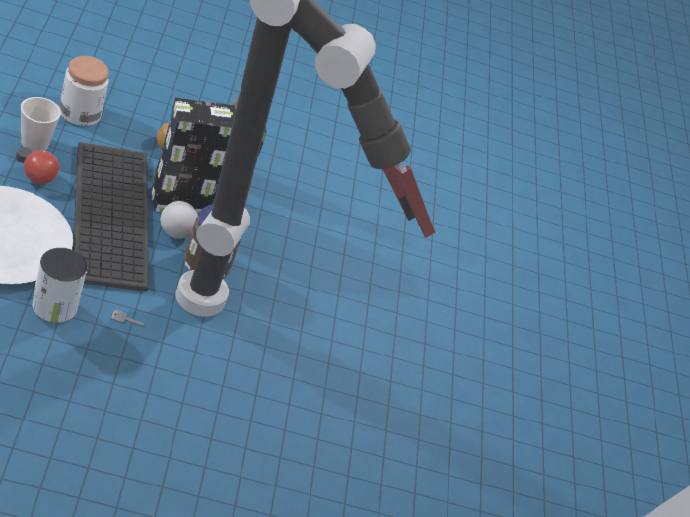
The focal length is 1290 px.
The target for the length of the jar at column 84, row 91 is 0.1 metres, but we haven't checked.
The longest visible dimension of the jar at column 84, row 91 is 0.13 metres.
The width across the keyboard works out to 0.13 metres.
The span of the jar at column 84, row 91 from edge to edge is 0.08 metres.
